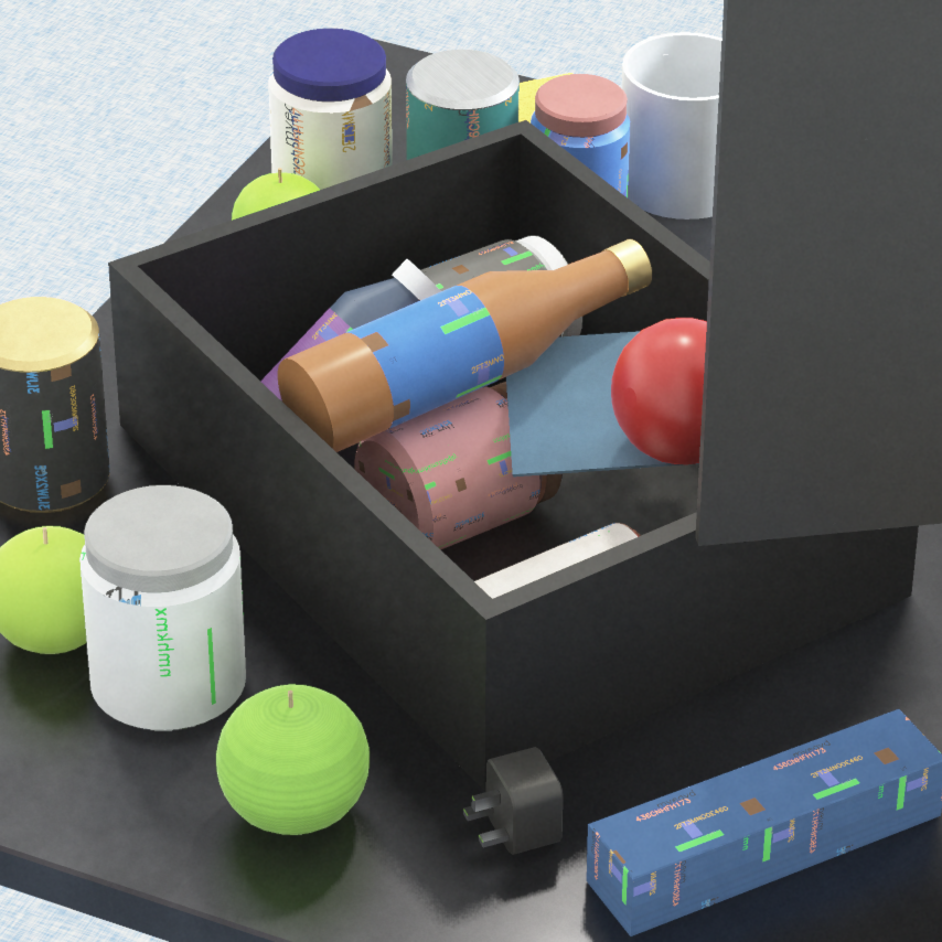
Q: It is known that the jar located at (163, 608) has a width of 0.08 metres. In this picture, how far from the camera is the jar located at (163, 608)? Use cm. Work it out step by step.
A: True size ≈ 8.0 cm (from the question)
Edge pixels: (85, 612), (241, 604)
Size in the image = sqrt((241 - 85)^2 + (612 - 604)^2) = 156 px
Focal length ≈ 3420 px
Depth = focal length * true size / size in the image = 3420 * 8.0 / 156 = 175.4 cm
